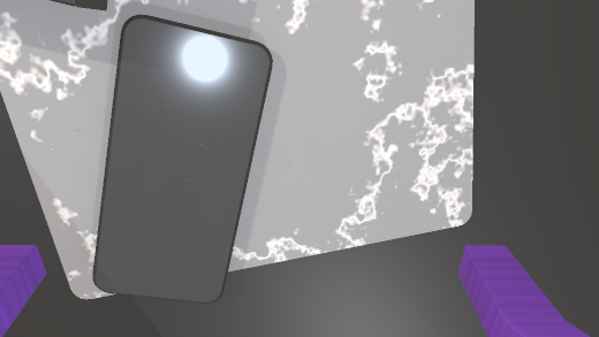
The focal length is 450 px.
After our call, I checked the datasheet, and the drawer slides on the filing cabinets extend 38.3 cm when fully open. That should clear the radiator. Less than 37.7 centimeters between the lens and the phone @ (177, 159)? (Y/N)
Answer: Y
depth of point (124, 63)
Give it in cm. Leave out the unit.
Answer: 22.1
